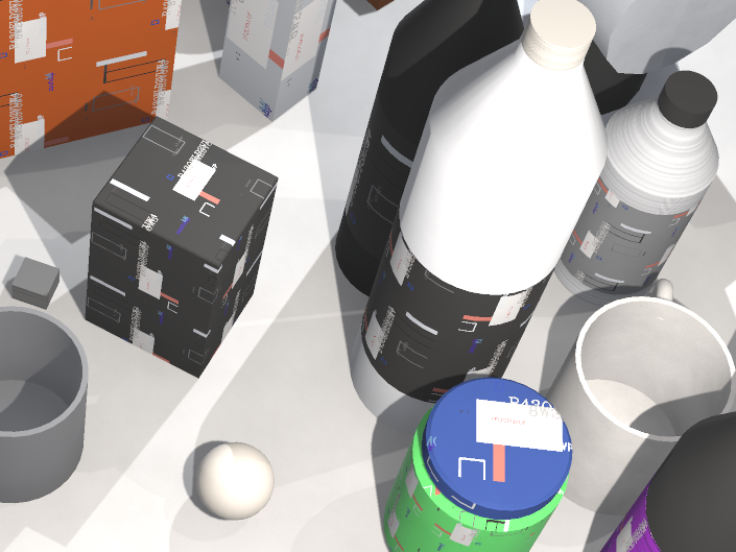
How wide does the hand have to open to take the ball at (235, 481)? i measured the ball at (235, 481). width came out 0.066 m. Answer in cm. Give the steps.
Real size = 6.6 cm (as stated)
No estimate is needed, so the answer is 6.6 cm.
